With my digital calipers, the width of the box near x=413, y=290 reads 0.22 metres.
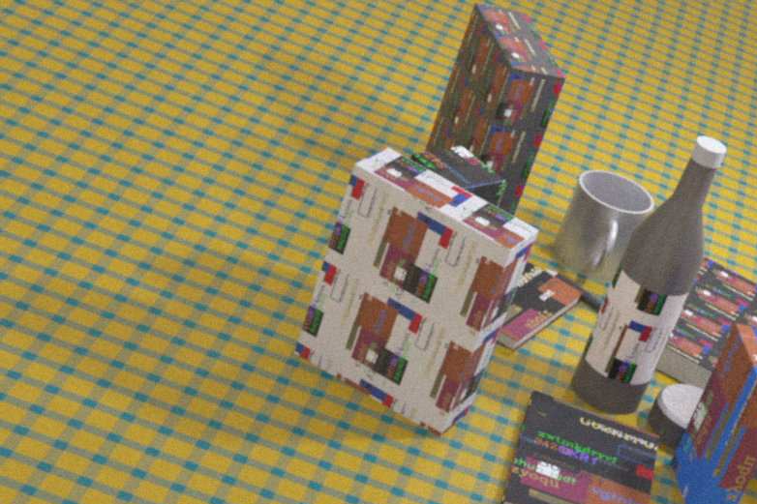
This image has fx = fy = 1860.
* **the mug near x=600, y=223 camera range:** 2.6 metres
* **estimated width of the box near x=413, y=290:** 0.22 metres
